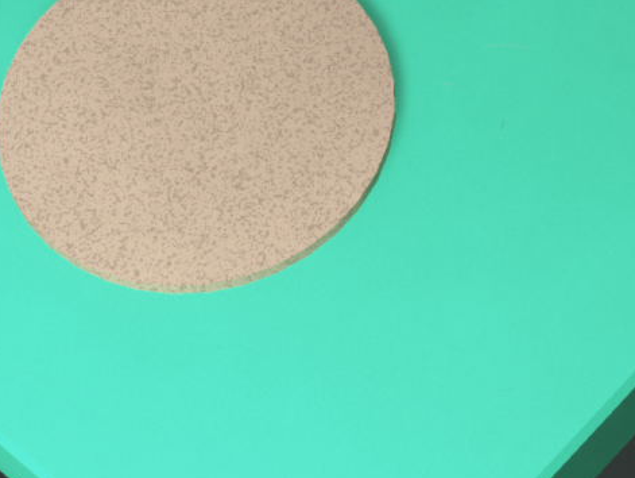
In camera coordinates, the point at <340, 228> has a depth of 0.657 m.
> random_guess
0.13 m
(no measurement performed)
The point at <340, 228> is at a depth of 0.657 m.
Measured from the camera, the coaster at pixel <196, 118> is 0.672 m away.
